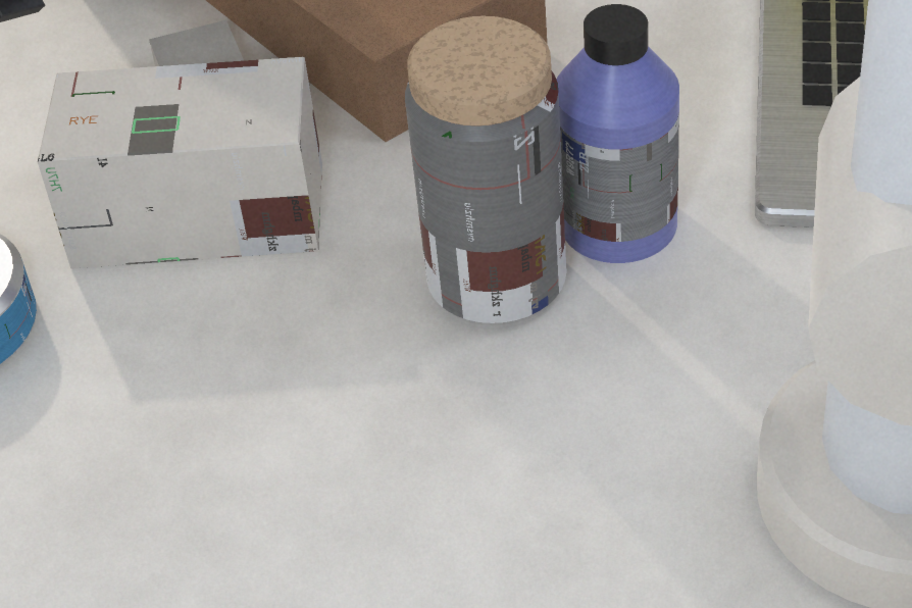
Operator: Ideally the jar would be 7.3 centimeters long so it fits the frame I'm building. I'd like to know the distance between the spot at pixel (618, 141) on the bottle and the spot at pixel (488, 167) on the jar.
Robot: 7.8 centimeters
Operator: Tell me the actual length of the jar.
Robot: 14.8 centimeters
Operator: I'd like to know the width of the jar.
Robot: 6.7 centimeters
